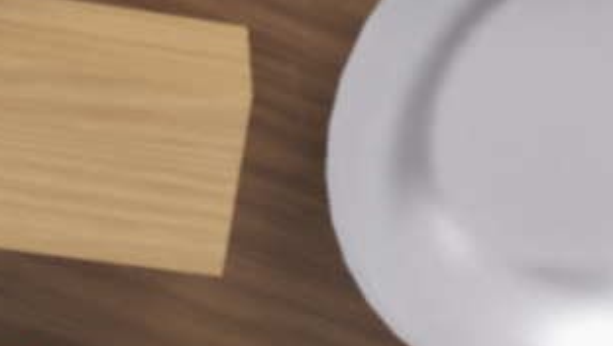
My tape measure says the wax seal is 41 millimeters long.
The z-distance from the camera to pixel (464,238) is 280 millimeters.
